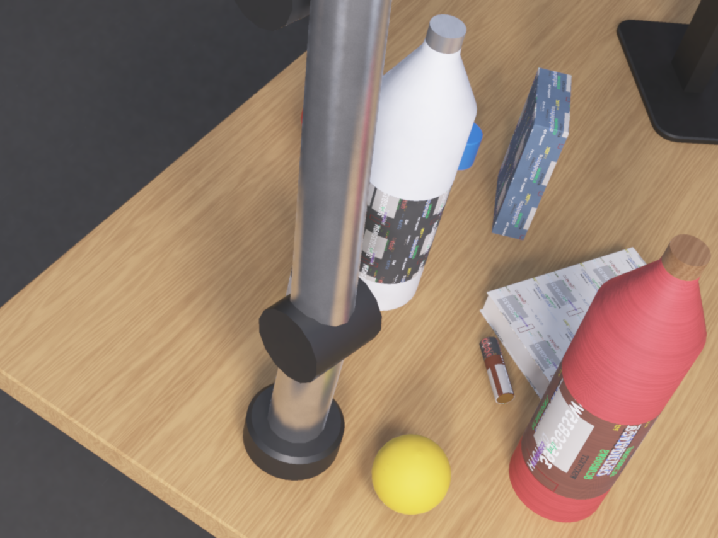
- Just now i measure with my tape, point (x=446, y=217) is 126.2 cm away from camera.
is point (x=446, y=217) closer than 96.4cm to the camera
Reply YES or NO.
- NO
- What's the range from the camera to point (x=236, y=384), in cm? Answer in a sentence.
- The range from the camera to point (x=236, y=384) is 107.7cm.
